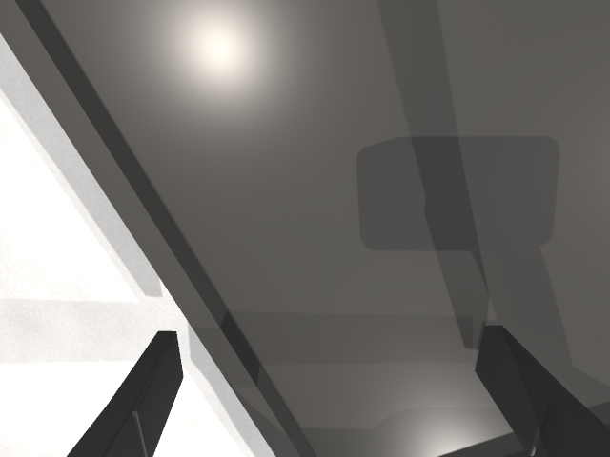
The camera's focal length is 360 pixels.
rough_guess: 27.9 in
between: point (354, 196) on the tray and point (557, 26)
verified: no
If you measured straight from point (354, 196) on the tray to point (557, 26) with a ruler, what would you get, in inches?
Just about 2.4 in.
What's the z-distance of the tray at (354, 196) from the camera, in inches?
Its depth is about 3.8 in.
